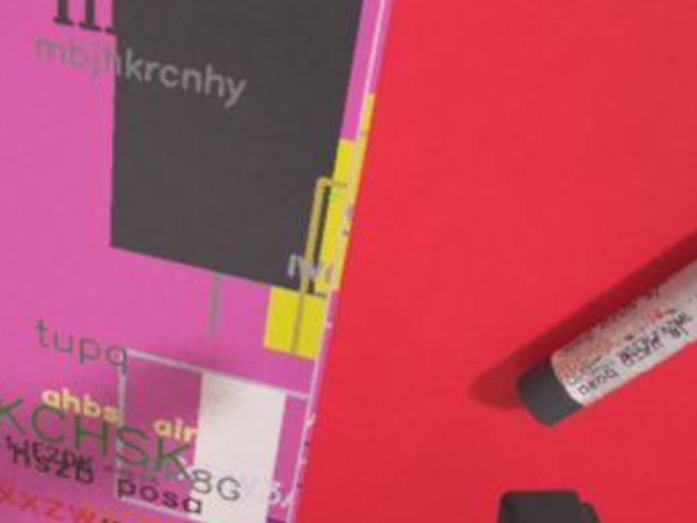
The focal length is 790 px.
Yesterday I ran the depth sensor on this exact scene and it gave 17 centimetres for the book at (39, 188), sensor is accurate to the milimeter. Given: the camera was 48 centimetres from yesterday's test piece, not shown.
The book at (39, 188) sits 17 centimetres from the camera.
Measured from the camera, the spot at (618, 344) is 19 centimetres away.
